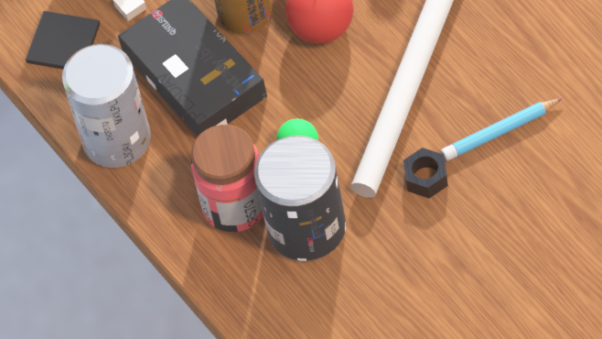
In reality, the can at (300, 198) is 0.07 m wide.
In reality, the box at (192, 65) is 0.08 m wide.
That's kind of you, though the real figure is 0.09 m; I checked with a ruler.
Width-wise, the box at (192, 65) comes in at 0.09 m.
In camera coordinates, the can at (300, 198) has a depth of 3.09 m.
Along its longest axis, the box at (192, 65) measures 0.15 m.
